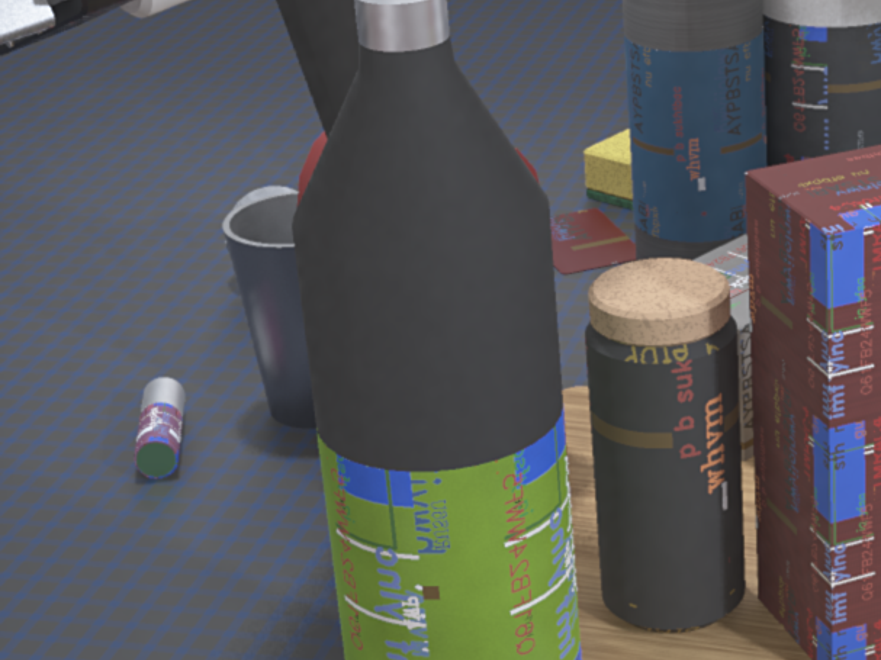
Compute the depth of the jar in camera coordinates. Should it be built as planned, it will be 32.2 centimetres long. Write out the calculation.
True size ≈ 15.7 cm
Edges: (656, 258), (679, 632)
Size in the image = √((679 - 656)² + (632 - 258)²) = 375 px
Focal length ≈ 2210 px
Distance = focal length × true size / size in the image = 2210 × 15.7 / 375 = 92.5 cm
